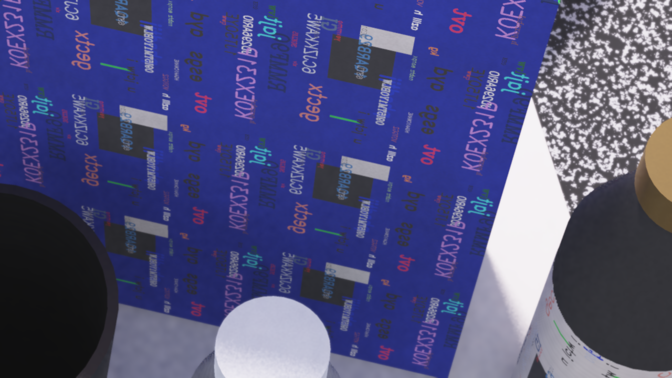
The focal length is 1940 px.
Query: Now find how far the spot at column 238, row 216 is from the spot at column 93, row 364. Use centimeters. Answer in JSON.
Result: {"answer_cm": 8.4}
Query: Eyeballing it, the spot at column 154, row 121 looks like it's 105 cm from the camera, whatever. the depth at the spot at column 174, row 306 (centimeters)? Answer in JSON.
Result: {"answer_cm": 64.2}
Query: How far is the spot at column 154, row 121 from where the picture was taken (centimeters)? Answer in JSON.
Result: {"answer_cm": 54.4}
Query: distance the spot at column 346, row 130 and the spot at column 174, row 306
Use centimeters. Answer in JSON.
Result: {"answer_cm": 14}
